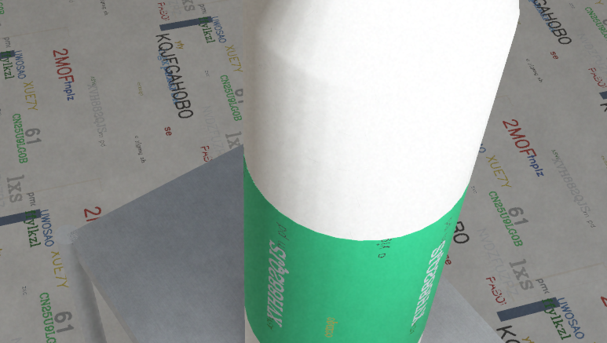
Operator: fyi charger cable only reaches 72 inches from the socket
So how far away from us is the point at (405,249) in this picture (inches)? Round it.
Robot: Approximately 14 inches.
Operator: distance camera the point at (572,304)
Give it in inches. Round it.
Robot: It's about 45 inches away.
